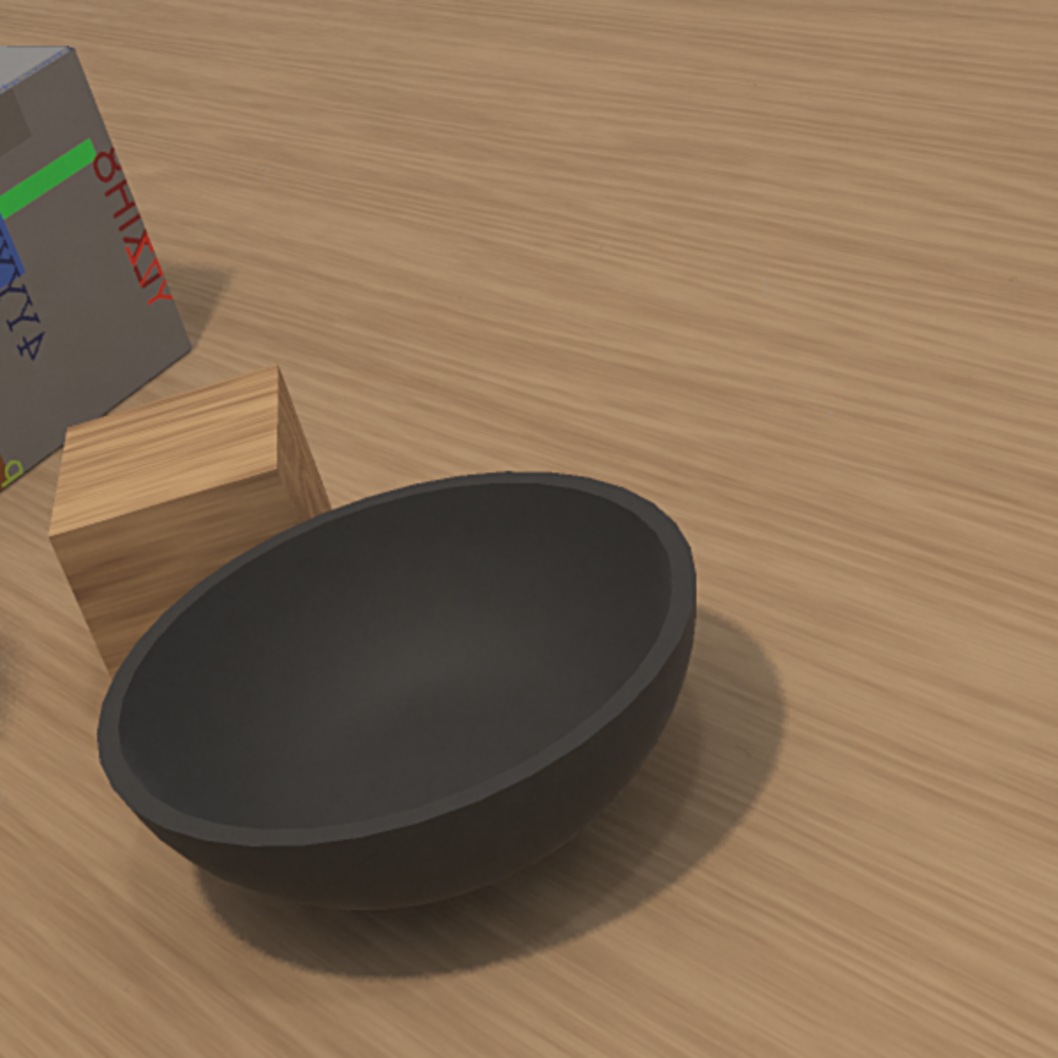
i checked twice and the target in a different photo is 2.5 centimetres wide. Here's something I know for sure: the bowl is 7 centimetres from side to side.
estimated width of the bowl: 7 centimetres
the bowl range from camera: 32 centimetres
